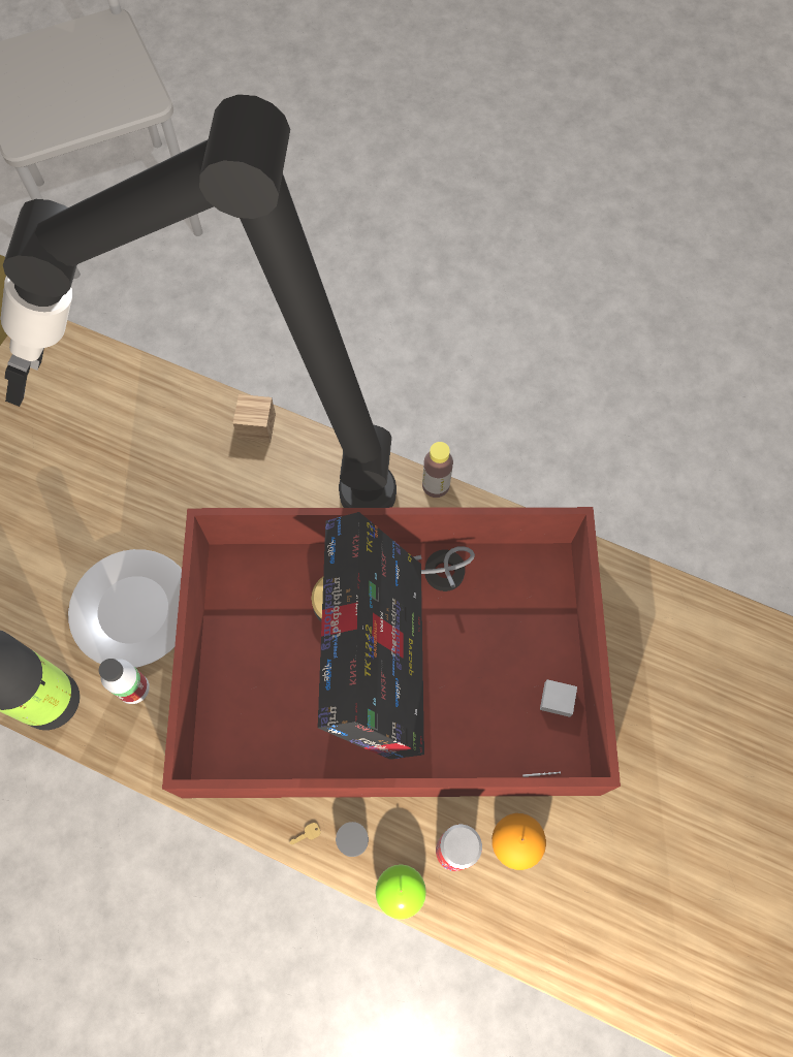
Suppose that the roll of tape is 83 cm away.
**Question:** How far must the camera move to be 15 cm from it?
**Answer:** 68 cm

